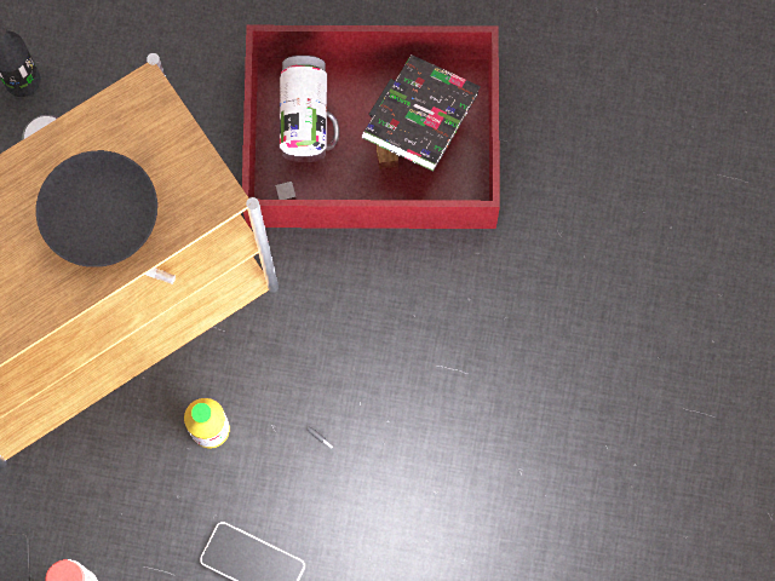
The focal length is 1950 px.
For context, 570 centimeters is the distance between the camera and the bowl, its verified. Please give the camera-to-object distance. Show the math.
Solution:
Distance ≈ 570.0 cm (your figure)
So the depth is 570.0 cm.
